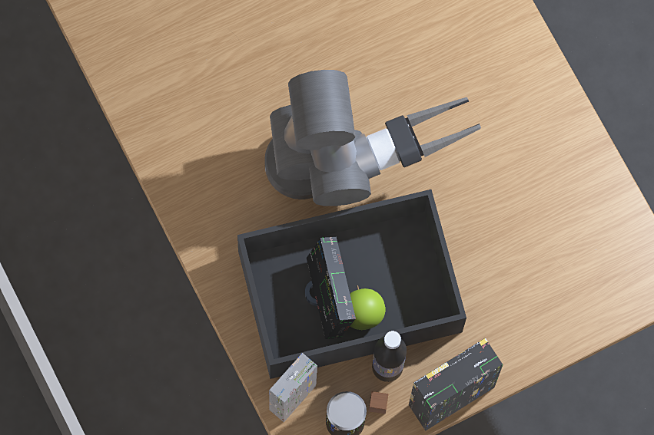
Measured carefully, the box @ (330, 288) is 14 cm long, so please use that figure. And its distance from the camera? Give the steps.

Real size = 14.0 cm (from the question)
Edges: (319, 240), (342, 335)
Apparent size = √((342 - 319)² + (335 - 240)²) = 98 px
Focal length ≈ 2640 px
Depth = focal length · real size / apparent size = 2640 · 14.0 / 98 = 377.1 cm
